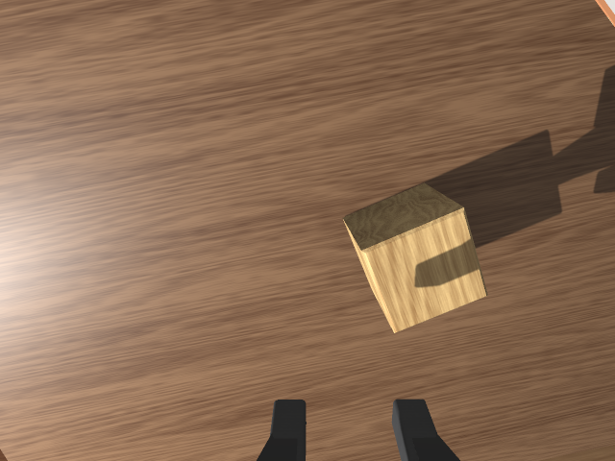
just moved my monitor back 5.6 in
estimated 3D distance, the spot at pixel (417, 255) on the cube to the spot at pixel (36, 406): 8.3 in
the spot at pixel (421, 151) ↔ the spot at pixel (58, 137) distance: 6.1 in
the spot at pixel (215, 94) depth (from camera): 6.1 in
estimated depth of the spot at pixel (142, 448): 8.5 in
